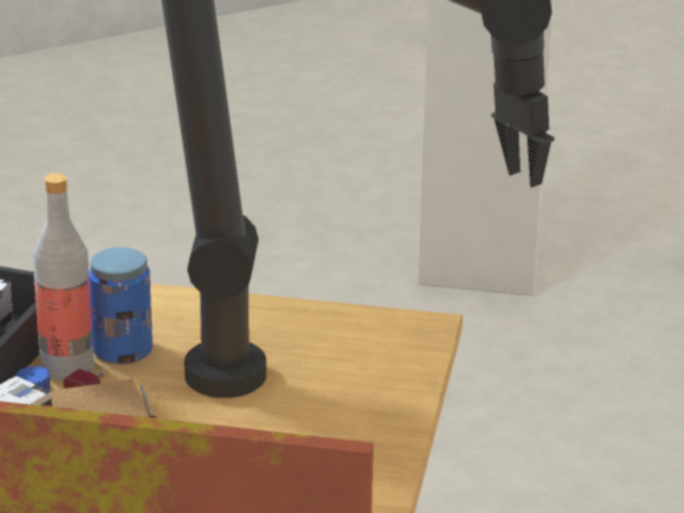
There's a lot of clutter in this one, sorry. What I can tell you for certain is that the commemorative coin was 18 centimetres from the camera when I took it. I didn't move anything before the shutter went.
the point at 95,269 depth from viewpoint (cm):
268
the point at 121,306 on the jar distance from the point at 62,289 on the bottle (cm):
10
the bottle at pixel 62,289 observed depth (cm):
262
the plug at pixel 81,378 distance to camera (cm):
265
